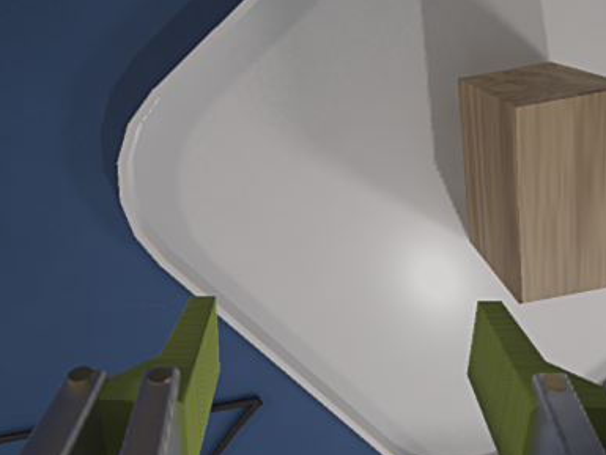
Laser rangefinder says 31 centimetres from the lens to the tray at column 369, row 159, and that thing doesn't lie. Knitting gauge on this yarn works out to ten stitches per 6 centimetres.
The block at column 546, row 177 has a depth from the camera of 24 centimetres.
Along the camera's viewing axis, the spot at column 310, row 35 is 28 centimetres out.
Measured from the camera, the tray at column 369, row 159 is 31 centimetres away.
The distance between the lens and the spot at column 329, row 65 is 29 centimetres.
